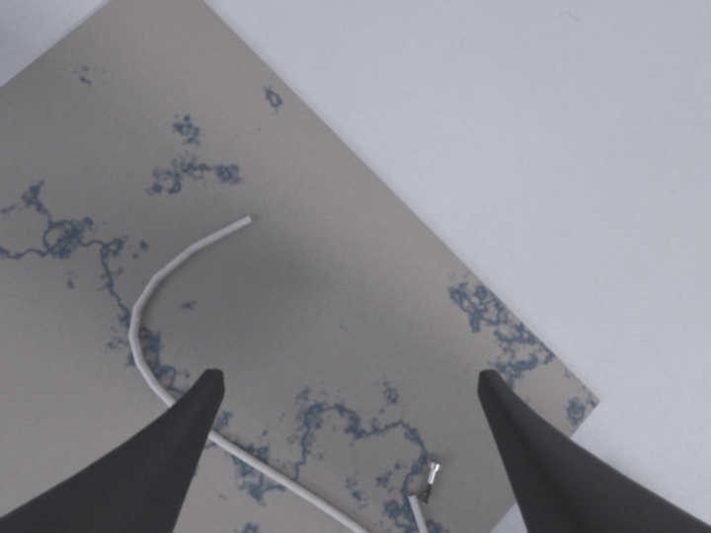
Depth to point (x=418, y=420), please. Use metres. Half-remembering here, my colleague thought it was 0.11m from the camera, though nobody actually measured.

0.201m

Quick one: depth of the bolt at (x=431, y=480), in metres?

0.195m

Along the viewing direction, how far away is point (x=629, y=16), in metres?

0.235m

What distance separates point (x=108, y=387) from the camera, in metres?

0.189m

